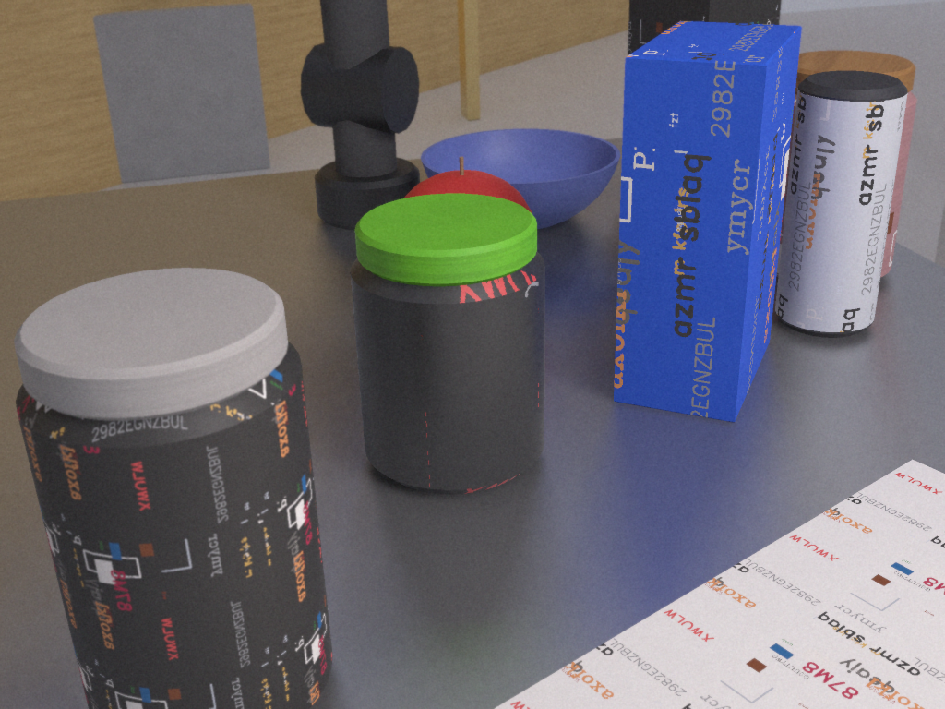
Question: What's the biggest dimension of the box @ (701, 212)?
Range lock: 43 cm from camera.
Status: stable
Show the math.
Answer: Distance = 43.0 cm (your figure)
Opposite edges: (675, 411), (715, 22)
Apparent size = √((715 − 675)² + (411 − 22)²) = 391 px
Focal length ≈ 1090 px
Real size = distance × apparent size / focal length = 43.0 × 391 / 1090 = 15.4 cm
